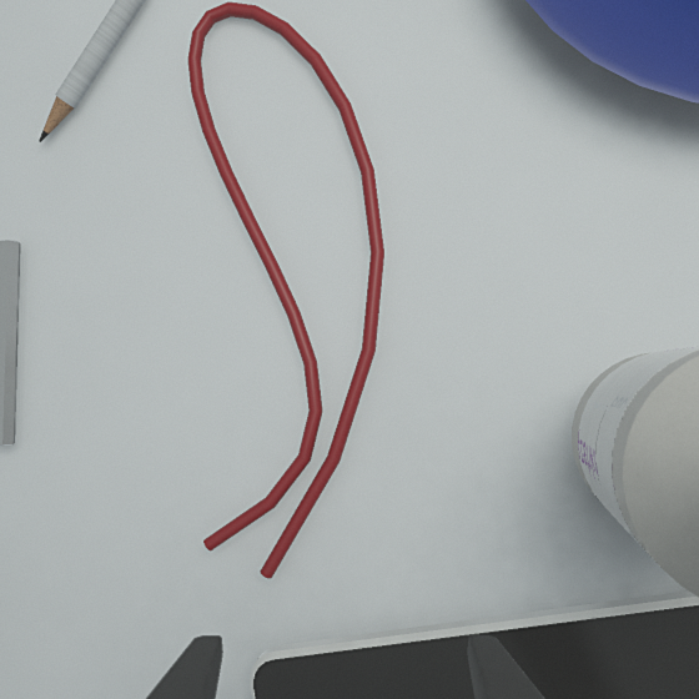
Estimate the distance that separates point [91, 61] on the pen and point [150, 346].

0.106 metres.

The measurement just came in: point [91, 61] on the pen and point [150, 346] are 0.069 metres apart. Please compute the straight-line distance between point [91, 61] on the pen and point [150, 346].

0.069 metres.

